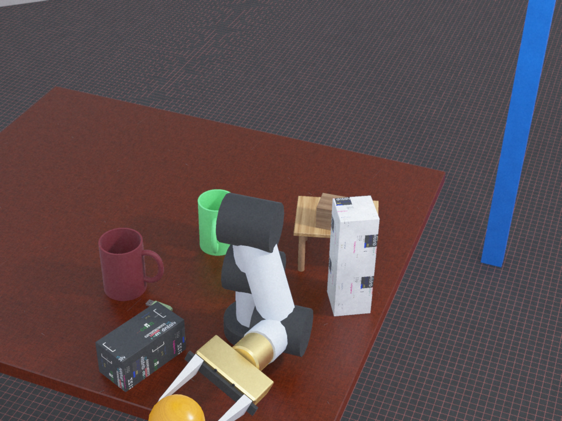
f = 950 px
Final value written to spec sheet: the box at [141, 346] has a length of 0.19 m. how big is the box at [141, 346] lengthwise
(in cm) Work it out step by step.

Real size = 19.0 cm (your figure)
No estimate is needed, so the answer is 19.0 cm.
